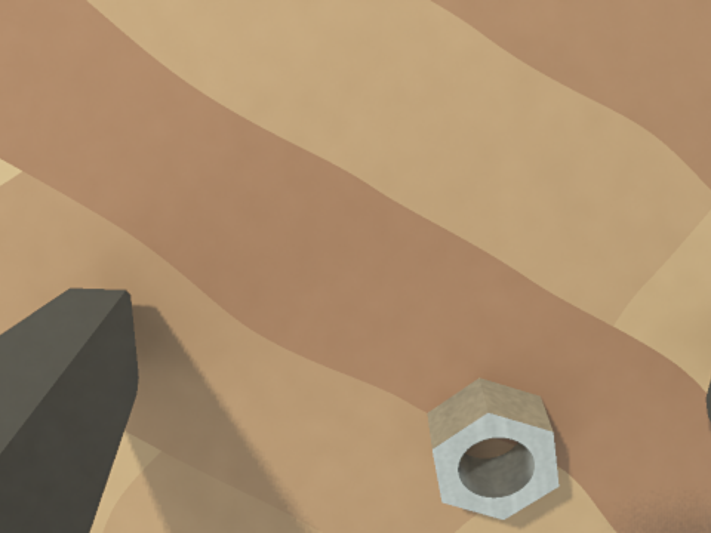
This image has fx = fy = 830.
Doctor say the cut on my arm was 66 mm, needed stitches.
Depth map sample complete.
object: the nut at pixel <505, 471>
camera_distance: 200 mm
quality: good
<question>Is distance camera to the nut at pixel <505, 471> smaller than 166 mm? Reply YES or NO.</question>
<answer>NO.</answer>
